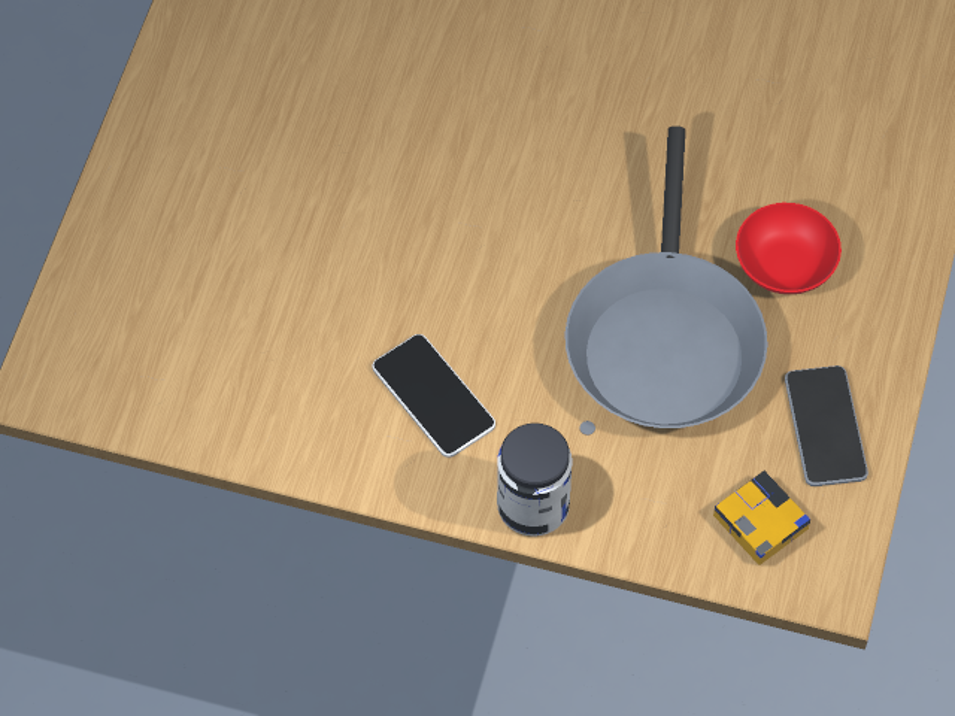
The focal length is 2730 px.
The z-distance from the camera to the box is 314 centimetres.
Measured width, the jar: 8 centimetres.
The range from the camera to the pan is 320 centimetres.
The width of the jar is 8 centimetres.
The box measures 8 centimetres across.
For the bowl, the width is 12 centimetres.
